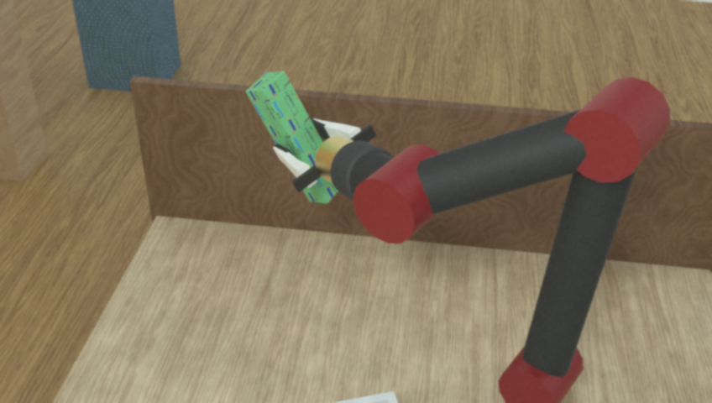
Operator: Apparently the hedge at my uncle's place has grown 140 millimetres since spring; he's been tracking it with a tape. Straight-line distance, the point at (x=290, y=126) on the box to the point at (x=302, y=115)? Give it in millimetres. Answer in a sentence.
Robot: It's about 26 millimetres.
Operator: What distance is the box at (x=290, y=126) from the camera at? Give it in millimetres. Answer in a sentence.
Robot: The camera is 1102 millimetres from the box at (x=290, y=126).
